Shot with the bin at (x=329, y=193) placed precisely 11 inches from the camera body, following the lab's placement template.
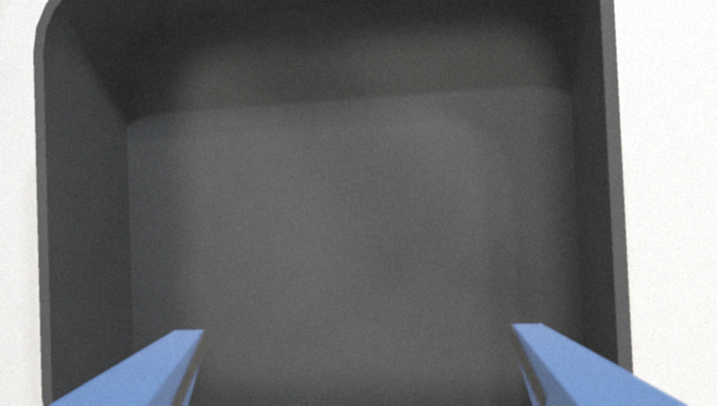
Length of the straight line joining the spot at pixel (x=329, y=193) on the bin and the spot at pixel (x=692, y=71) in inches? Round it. 7
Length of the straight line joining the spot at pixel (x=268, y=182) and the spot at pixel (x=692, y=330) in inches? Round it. 8
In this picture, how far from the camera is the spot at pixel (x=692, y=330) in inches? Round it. 10
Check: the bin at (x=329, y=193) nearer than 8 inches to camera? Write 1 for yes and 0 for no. 0
